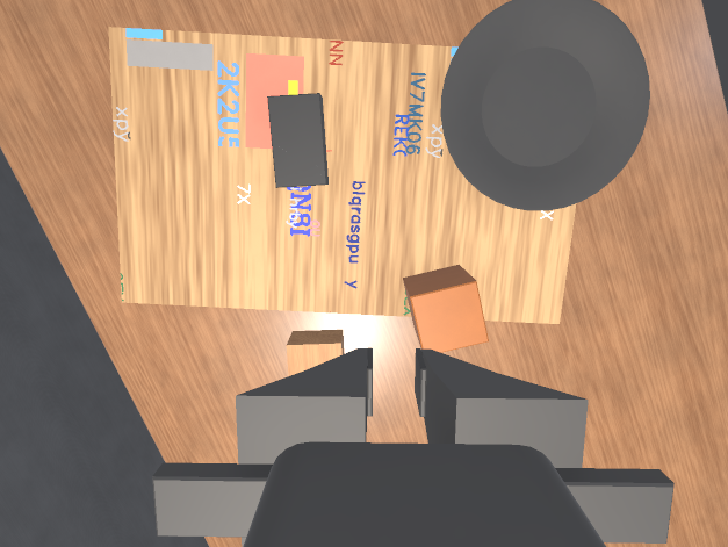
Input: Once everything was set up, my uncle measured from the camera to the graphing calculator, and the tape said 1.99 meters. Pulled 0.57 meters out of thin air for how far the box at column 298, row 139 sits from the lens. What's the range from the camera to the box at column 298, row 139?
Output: Maybe 0.427 meters.
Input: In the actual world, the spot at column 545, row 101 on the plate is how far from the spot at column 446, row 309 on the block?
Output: Somewhere around 0.213 meters.
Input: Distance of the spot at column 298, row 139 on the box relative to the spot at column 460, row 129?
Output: It's about 0.145 meters.
